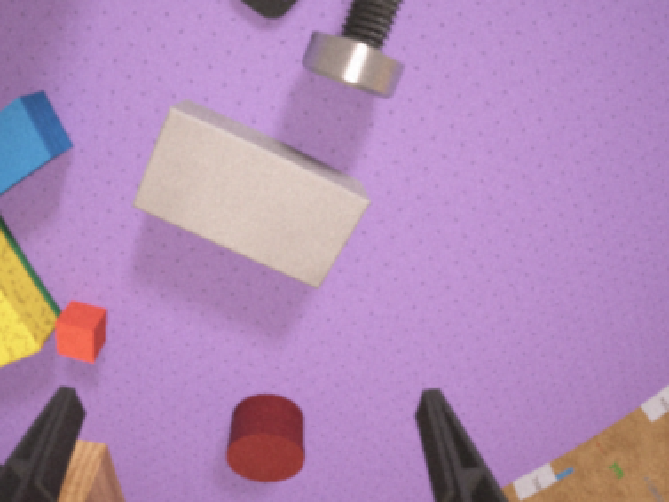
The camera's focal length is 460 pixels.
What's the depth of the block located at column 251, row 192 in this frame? 174 mm
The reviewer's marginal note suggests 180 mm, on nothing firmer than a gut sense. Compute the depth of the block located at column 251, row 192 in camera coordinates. 174 mm
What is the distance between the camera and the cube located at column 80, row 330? 205 mm
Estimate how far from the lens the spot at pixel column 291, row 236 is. 183 mm
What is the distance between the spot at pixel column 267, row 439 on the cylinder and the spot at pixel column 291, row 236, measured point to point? 117 mm
